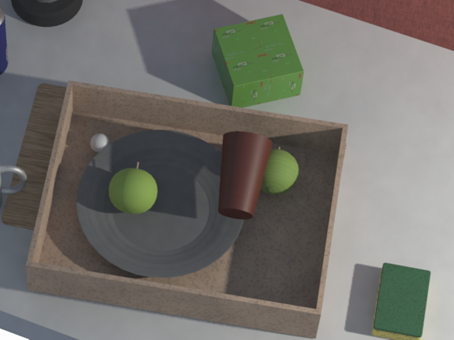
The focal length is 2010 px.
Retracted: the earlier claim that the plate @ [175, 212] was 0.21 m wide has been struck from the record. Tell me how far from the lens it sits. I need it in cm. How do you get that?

Actual size ≈ 20.8 cm
Edge pixels: (82, 229), (219, 184)
Size in pixels = √((219 - 82)² + (229 - 184)²) = 144 px
Distance = focal length · actual size / size in pixels = 2010 · 20.8 / 144 = 290.3 cm
